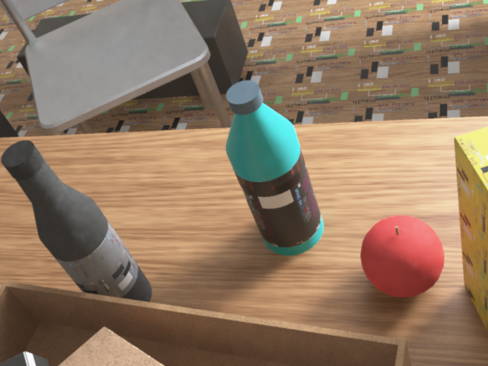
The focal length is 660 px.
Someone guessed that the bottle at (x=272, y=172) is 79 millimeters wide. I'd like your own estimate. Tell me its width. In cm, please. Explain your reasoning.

Distance ≈ 61.2 cm
Opposite edges: (238, 180), (302, 154)
Size in pixels = √((302 - 238)² + (180 - 154)²) = 69 px
Real size = distance × size in pixels / focal length = 61.2 × 69 / 660 = 6.4 cm
